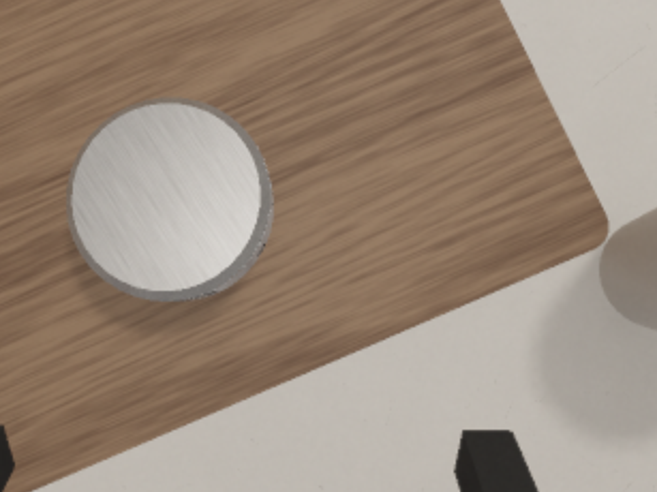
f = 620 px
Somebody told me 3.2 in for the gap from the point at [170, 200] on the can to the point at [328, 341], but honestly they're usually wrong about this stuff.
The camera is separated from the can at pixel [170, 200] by 9.6 in.
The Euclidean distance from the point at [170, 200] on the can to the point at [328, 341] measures 3.7 in.
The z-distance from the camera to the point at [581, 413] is 11 in.
